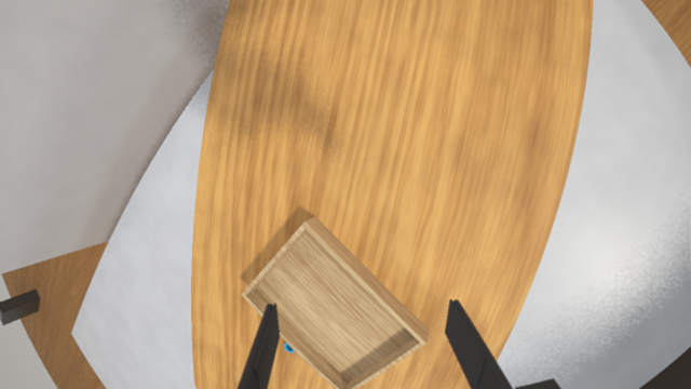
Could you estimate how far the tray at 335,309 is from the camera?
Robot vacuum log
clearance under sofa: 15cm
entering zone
Depth: 32.9cm.
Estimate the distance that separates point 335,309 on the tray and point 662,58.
roughly 40.7cm
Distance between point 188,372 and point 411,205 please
Close to 43.2cm.
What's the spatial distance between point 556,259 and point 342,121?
Approximately 23.1cm.
